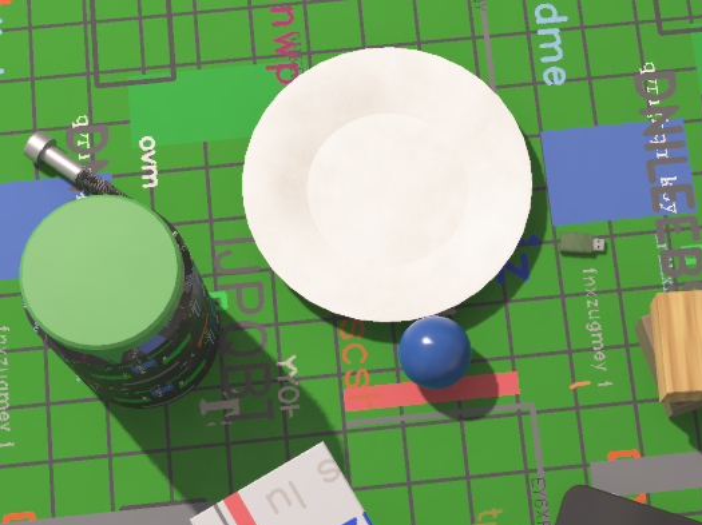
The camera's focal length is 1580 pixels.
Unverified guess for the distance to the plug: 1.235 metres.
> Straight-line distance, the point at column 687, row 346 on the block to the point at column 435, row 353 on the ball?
Around 0.142 metres
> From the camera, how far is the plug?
Around 0.951 metres
